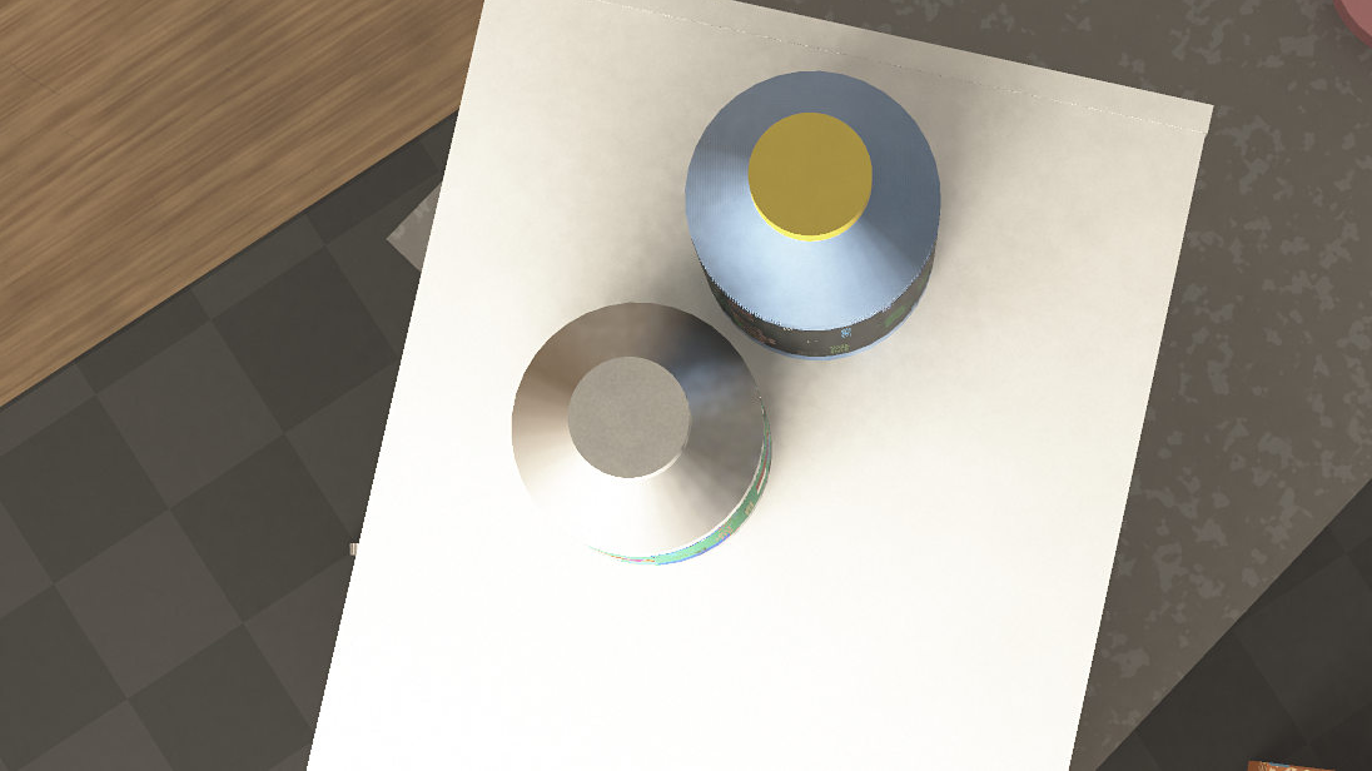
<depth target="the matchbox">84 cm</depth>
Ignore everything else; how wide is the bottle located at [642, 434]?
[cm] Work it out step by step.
Distance from the camera ≈ 118.3 cm
Endpoints: (521, 475), (759, 396)
Size in the image = √((759 - 521)² + (475 - 396)²) = 251 px
Focal length ≈ 4650 px
Physical size = distance from the camera × size in the image / focal length = 118.3 × 251 / 4650 = 6.4 cm
